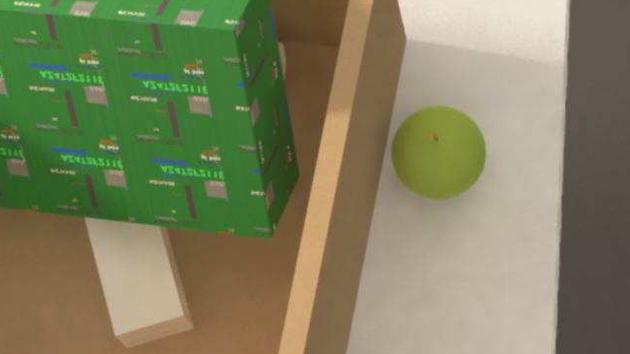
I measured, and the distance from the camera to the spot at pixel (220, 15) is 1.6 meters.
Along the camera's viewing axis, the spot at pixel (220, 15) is 1.6 meters out.
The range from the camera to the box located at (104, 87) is 1.66 meters.
